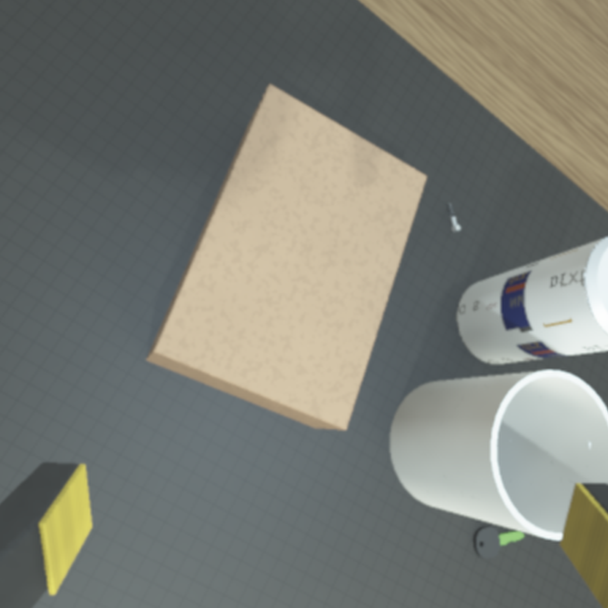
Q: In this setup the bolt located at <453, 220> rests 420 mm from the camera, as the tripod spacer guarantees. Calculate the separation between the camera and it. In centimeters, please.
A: Using the given value, 42 cm.
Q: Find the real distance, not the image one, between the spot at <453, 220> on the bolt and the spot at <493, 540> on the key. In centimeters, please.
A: It comes to 24.4 cm.
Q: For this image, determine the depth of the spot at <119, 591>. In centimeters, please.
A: It's 28.6 cm away.
